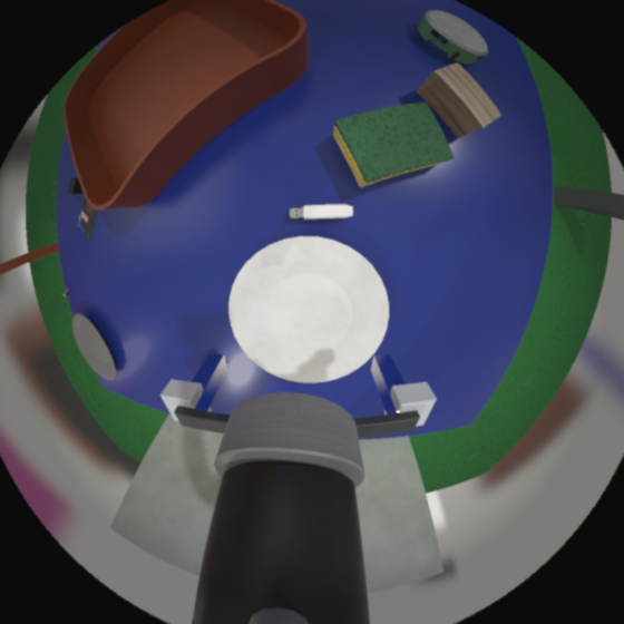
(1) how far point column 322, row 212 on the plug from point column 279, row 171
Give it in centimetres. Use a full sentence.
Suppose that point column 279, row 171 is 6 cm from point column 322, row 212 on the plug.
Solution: From point column 322, row 212 on the plug to point column 279, row 171 it is 6 cm.
